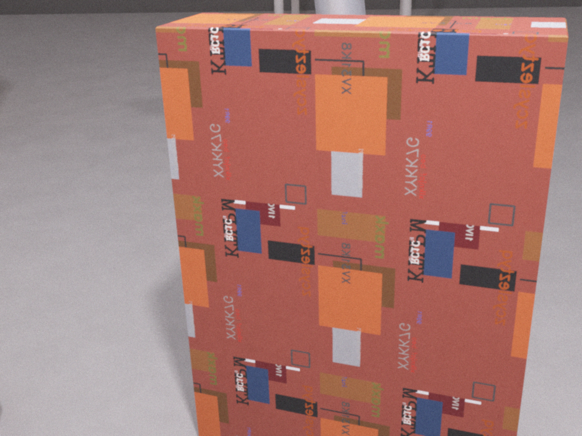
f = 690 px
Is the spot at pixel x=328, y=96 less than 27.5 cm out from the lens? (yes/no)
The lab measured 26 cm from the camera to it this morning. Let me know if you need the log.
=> Yes
